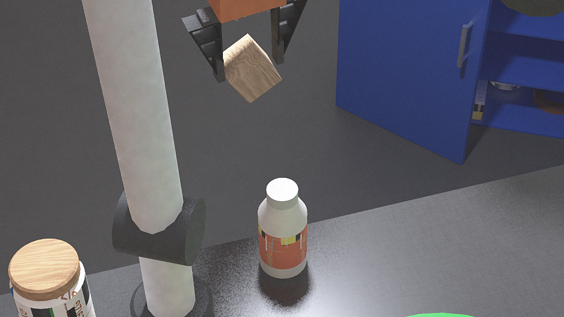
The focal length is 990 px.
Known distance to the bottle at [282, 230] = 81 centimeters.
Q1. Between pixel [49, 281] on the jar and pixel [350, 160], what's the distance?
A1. roughly 129 centimeters

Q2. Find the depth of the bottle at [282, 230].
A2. 81 centimeters

